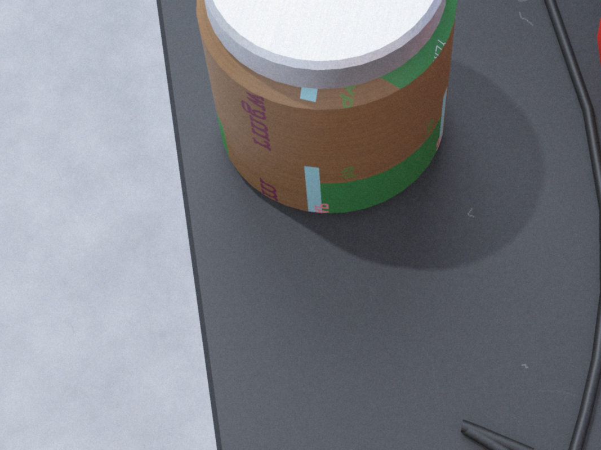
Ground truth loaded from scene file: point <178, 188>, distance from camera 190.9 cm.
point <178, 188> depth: 190.9 cm
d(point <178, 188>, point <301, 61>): 137.5 cm
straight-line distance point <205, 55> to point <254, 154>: 5.7 cm
